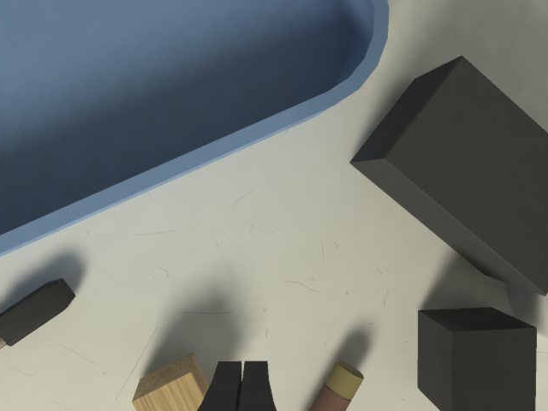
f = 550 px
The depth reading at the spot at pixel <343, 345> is 28.9 cm.
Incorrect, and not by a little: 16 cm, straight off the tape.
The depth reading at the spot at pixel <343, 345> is 16 cm.
